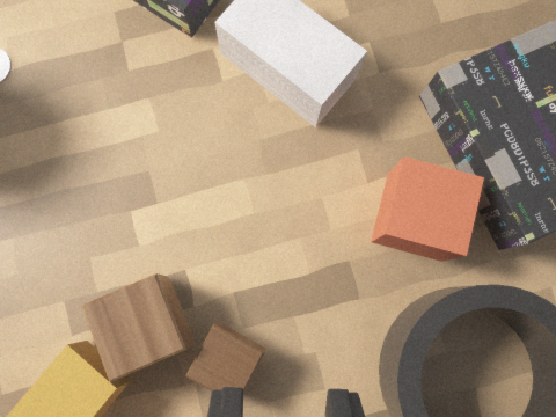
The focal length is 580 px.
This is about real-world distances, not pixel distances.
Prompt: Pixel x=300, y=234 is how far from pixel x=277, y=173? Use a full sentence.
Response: A string stretched from pixel x=277, y=173 to pixel x=300, y=234 would measure 4 centimeters.

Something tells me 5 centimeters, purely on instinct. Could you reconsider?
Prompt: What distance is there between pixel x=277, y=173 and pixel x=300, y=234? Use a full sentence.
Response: The direct distance between pixel x=277, y=173 and pixel x=300, y=234 works out to 4 centimeters.

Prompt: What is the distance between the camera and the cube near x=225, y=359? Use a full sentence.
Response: The camera depth at the cube near x=225, y=359 is 30.3 centimeters.

